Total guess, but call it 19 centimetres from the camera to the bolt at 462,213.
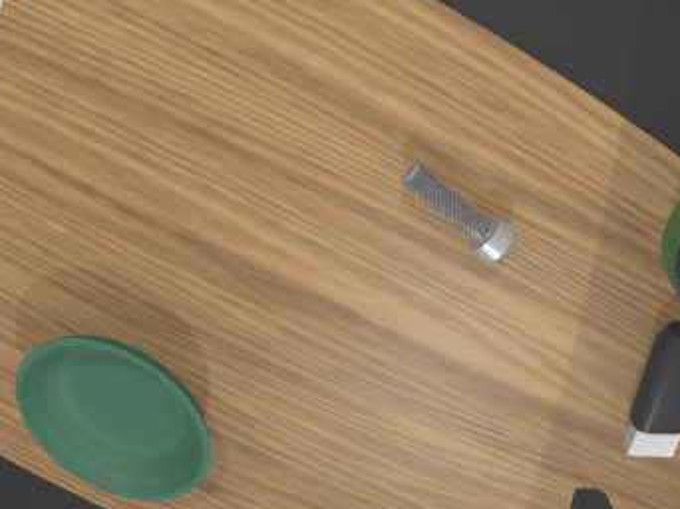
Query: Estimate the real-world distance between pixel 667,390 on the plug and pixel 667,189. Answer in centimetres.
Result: Close to 7 centimetres.
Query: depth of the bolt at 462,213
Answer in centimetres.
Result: That's 18.7 centimetres.
